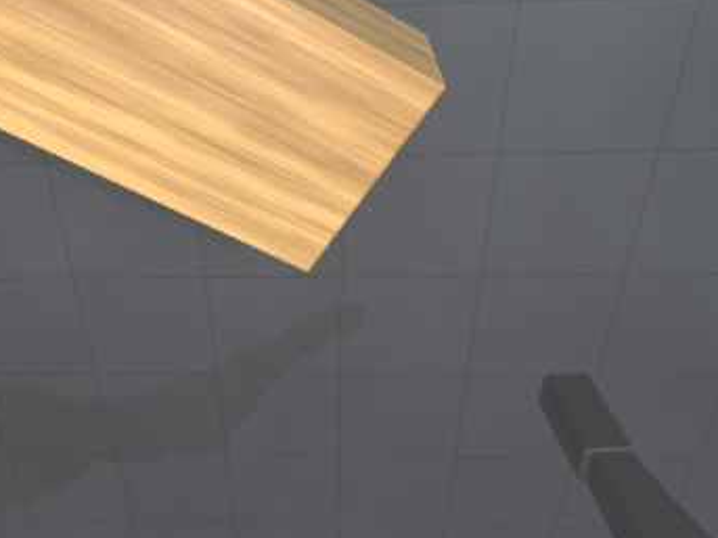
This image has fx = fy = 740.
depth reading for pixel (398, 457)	24.5 centimetres
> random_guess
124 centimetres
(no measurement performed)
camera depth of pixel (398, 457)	24.5 centimetres
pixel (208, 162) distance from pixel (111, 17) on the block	3.3 centimetres
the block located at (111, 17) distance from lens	12.4 centimetres
